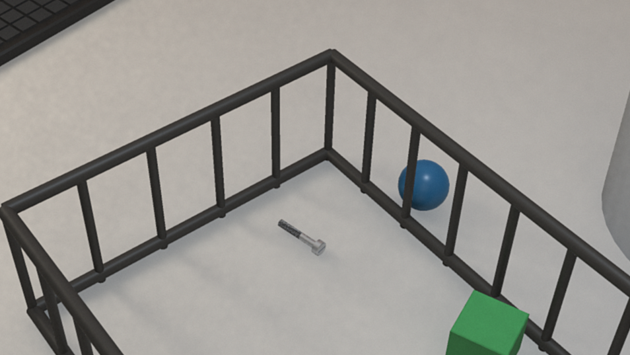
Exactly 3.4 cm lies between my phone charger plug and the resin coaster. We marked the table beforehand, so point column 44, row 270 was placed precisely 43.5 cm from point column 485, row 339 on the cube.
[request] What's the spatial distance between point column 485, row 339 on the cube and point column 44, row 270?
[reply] 43.5 cm
